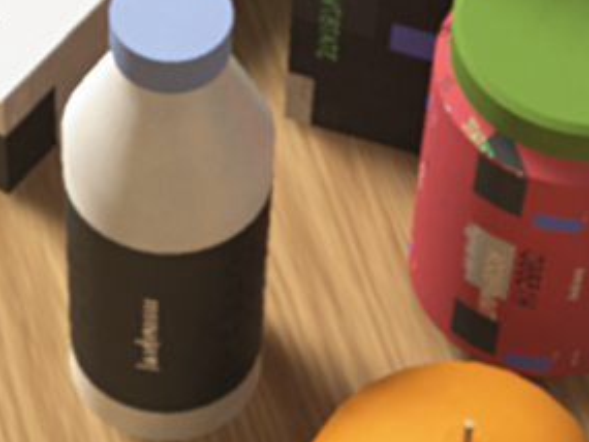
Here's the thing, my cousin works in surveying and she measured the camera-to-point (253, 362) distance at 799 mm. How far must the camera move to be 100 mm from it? 699 mm
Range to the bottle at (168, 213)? 714 mm
